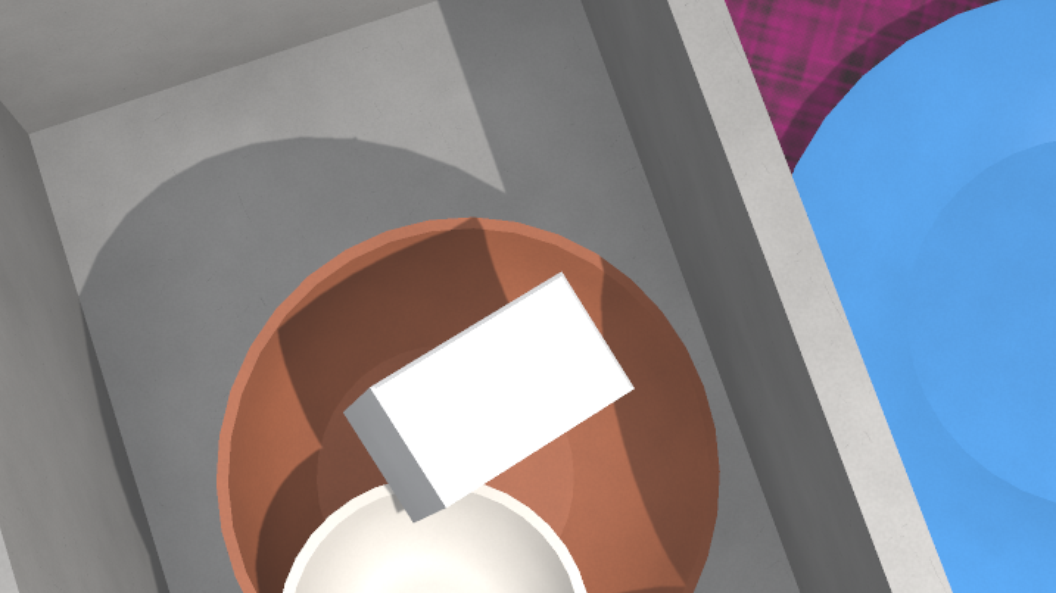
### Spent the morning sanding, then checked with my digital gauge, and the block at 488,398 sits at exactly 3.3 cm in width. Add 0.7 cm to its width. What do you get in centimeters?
4 cm

